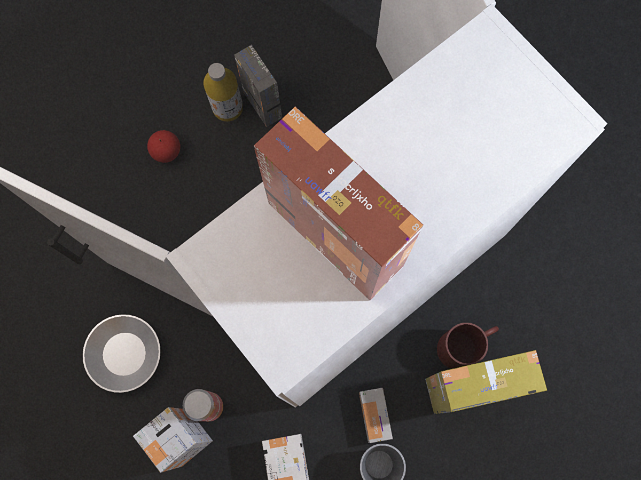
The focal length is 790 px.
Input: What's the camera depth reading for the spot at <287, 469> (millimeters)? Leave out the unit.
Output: 1367
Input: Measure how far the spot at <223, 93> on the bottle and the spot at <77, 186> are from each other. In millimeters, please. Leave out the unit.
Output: 356
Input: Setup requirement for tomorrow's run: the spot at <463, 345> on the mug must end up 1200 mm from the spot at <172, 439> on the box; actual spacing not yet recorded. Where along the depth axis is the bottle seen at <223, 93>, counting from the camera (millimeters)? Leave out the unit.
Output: 1471
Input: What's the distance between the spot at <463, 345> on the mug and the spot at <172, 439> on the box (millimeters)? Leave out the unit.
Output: 564
